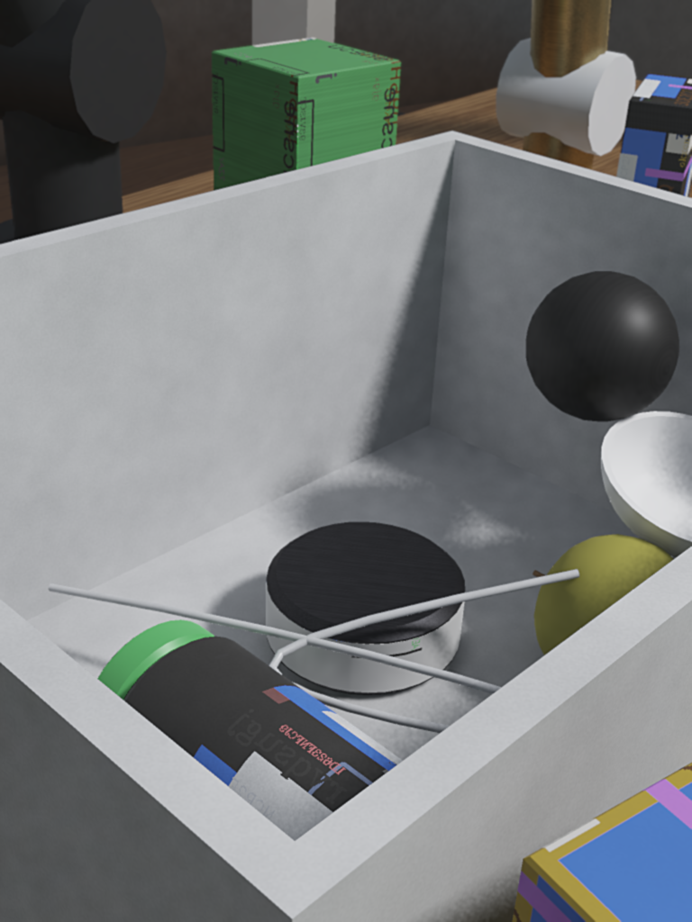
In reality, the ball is 65 millimeters wide.
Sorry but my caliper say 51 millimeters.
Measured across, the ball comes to 51 millimeters.
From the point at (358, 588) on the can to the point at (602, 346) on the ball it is 113 millimeters.
